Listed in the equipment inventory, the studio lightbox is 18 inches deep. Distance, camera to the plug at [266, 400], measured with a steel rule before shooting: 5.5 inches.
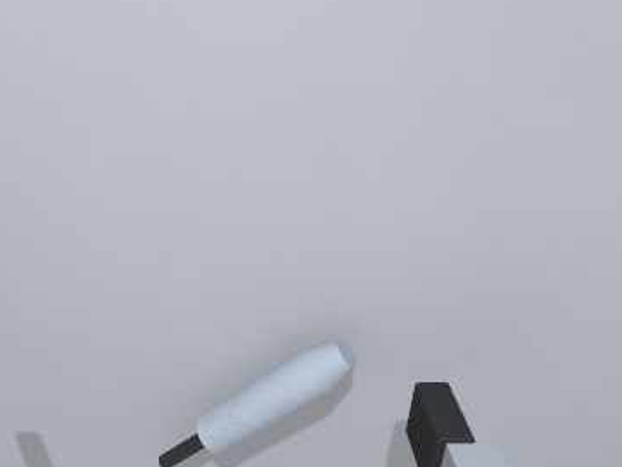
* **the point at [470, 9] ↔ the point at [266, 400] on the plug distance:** 3.8 inches
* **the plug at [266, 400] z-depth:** 5.5 inches
